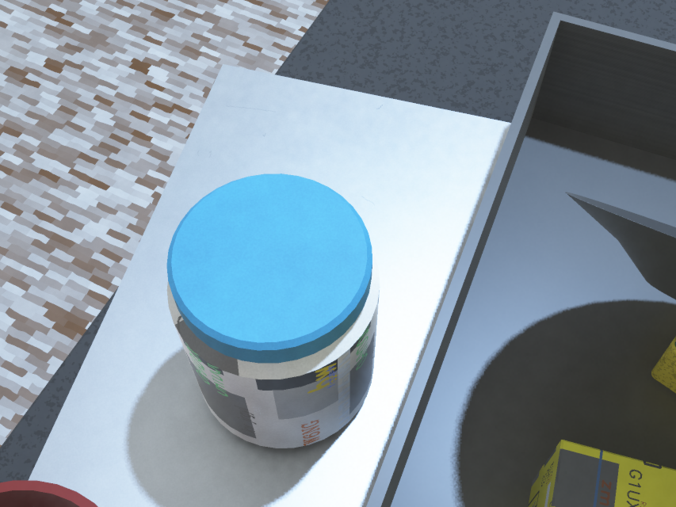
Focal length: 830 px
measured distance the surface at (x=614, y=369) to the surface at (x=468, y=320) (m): 0.071
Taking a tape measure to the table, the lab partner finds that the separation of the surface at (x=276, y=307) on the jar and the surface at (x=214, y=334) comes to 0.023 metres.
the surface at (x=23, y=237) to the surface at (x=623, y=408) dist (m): 1.347
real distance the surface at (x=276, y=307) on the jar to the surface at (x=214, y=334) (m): 0.023
